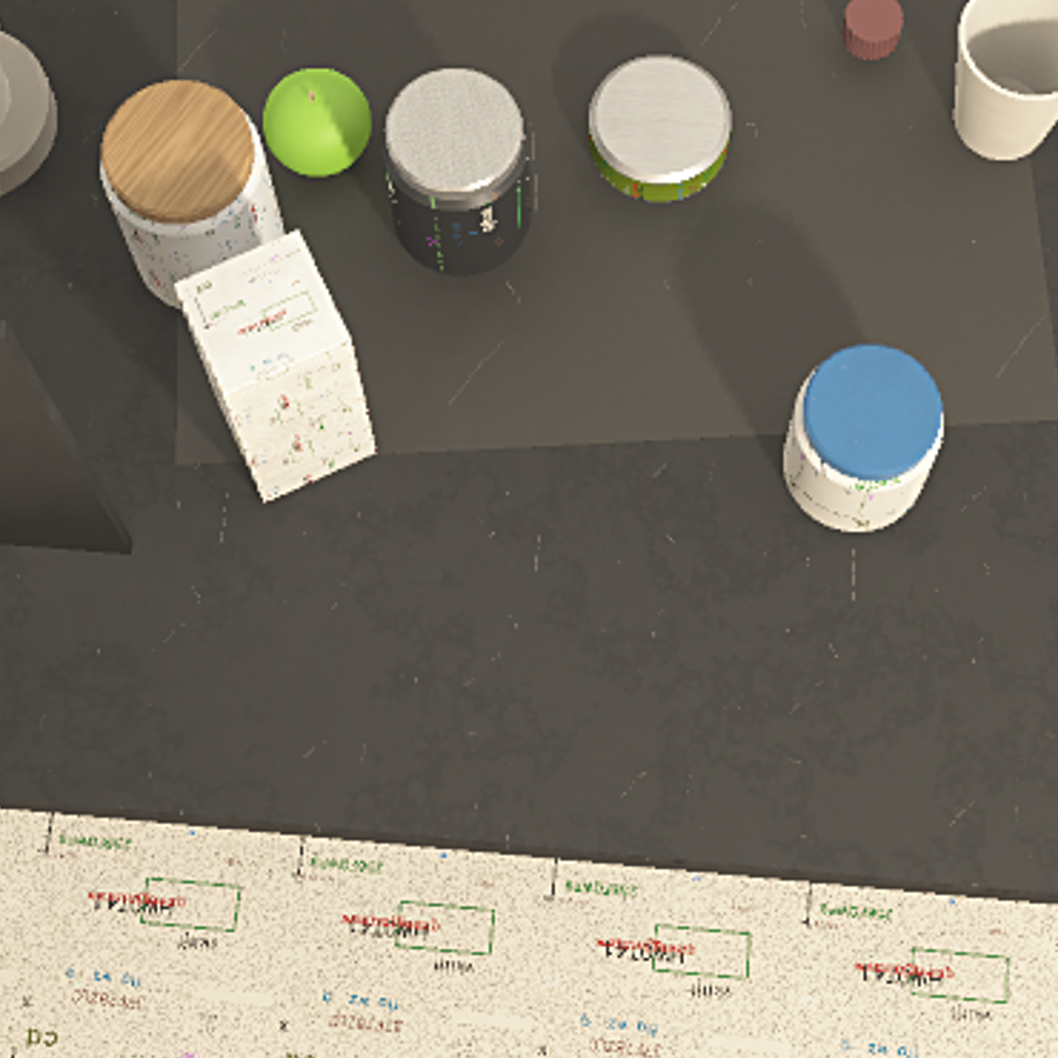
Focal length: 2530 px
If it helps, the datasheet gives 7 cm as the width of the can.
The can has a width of 7 cm.
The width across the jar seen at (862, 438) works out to 7 cm.
